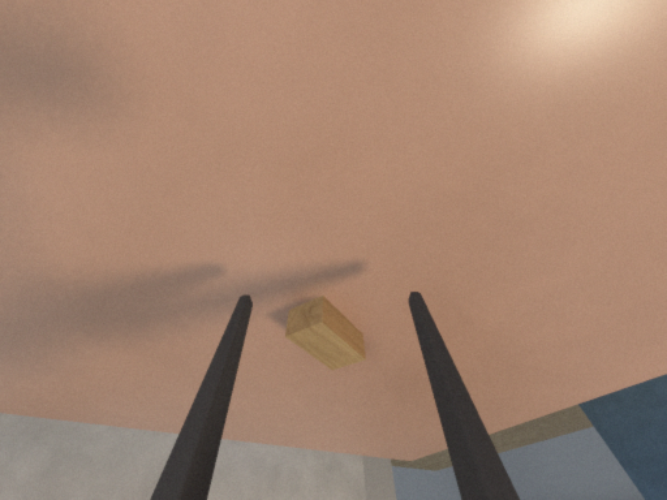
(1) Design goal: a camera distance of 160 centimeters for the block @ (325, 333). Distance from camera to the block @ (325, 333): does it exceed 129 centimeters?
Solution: no
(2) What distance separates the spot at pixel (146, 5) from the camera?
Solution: 8 centimeters
